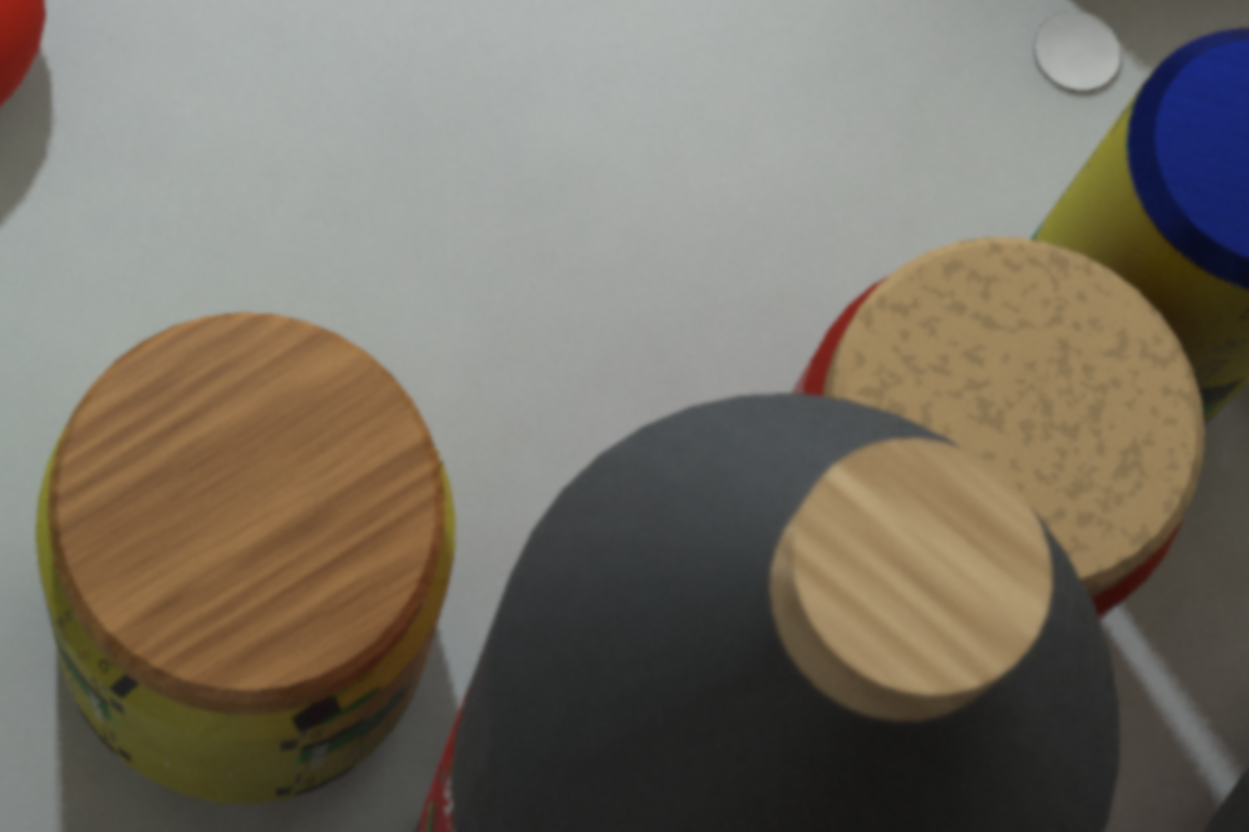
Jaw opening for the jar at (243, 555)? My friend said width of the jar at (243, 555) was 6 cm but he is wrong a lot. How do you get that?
Distance from the camera ≈ 57.8 cm
Edges: (38, 503), (439, 609)
Size in pixels = sqrt((439 - 38)^2 + (609 - 503)^2) = 415 px
Focal length ≈ 3070 px
True size = distance from the camera * size in pixels / focal length = 57.8 * 415 / 3070 = 7.8 cm
